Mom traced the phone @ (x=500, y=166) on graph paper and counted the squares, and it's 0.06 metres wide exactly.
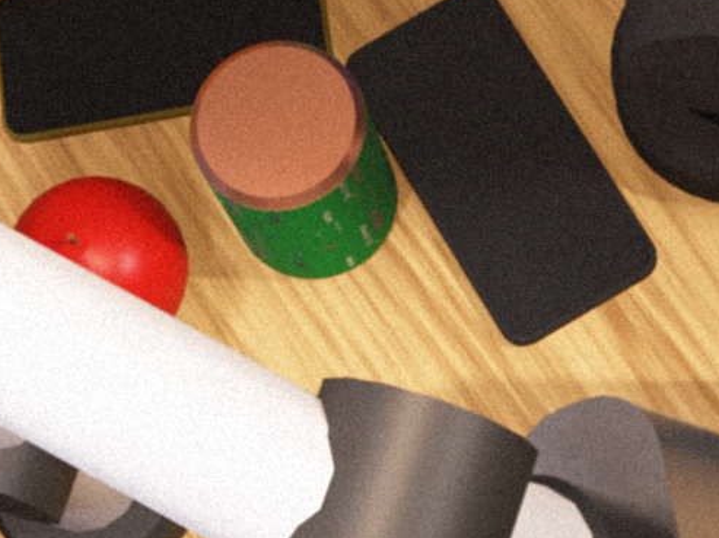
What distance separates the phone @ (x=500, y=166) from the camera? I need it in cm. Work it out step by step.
Physical span ≈ 6.0 cm (your figure)
Edges: (427, 209), (573, 119)
Apparent span = √((573 − 427)² + (209 − 119)²) = 172 px
Focal length ≈ 2800 px
Depth = focal length × physical span ÷ apparent span = 2800 × 6.0 ÷ 172 = 97.7 cm
